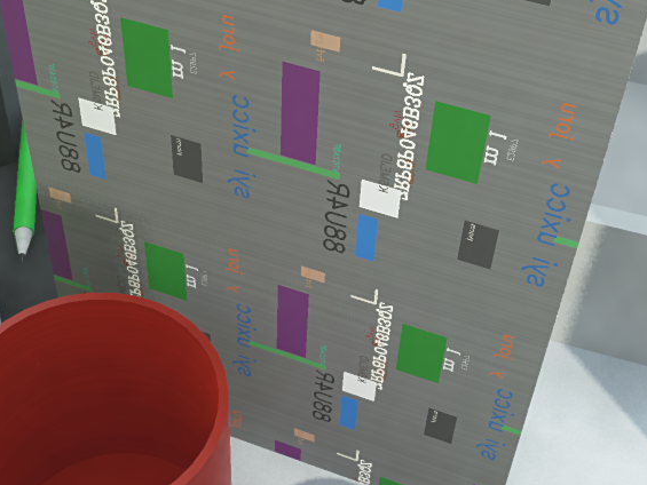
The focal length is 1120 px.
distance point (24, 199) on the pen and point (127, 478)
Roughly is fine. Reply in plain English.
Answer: About 16 cm.
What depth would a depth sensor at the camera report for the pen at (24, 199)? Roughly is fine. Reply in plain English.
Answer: Estimated at 53 cm.
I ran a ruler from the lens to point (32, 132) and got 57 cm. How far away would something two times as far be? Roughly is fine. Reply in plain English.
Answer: That would be 114 cm.
